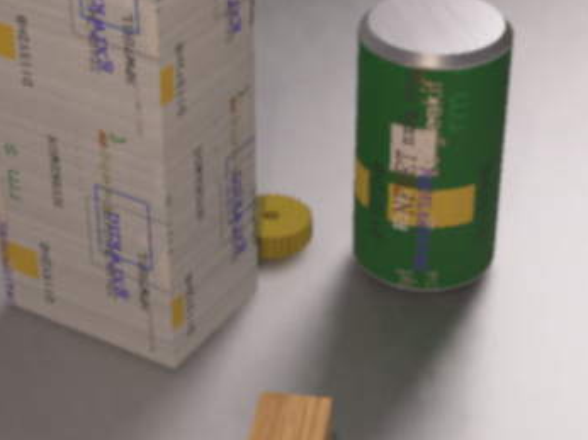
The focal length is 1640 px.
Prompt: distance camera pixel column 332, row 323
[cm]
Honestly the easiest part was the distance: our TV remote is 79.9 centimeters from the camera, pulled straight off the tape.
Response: 72.4 centimeters

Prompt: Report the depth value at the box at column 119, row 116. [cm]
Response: 63.8 centimeters

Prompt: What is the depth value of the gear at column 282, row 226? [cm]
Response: 76.5 centimeters

